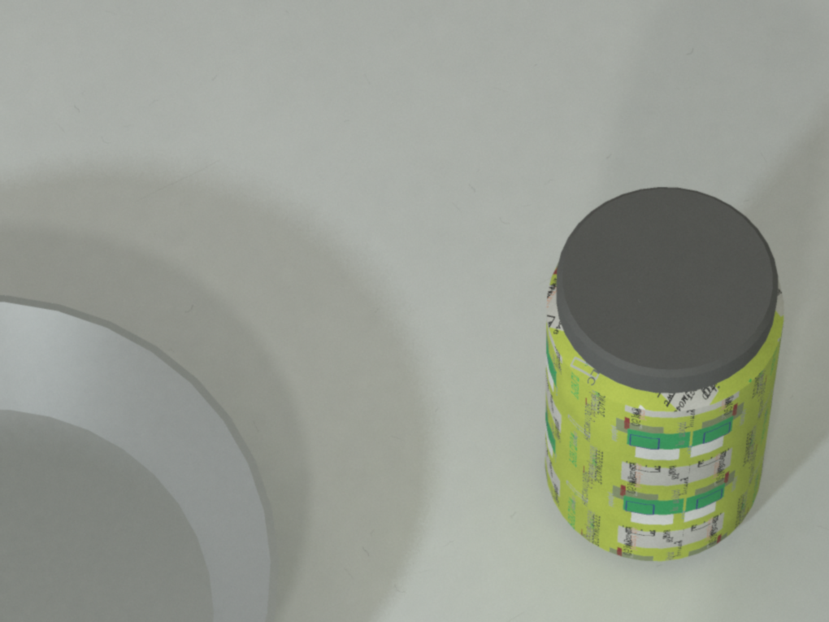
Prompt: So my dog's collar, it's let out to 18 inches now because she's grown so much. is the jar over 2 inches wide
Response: Yes.

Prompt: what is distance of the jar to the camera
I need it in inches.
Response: 40 inches.

